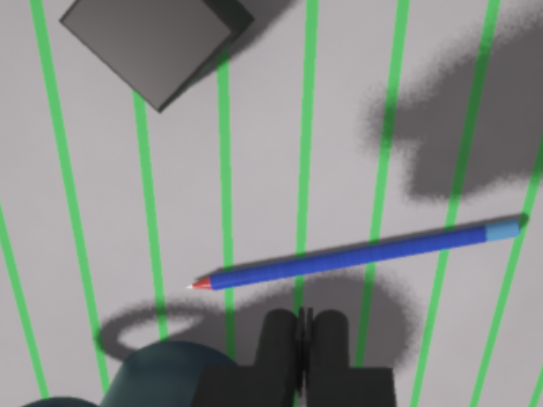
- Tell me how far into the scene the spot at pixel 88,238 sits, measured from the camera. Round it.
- 24 cm
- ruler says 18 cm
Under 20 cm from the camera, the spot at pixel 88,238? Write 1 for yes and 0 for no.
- 1
